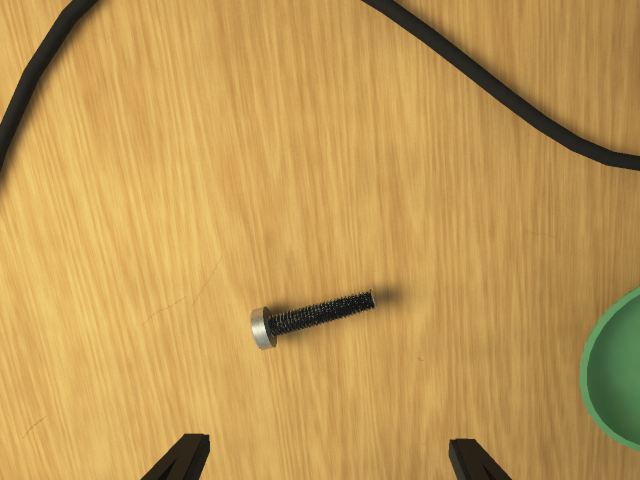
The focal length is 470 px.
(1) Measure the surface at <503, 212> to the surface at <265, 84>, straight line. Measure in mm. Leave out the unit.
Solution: 117
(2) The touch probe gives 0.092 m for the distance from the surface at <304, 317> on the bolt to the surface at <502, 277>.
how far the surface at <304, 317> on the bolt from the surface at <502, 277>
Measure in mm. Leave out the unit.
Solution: 92
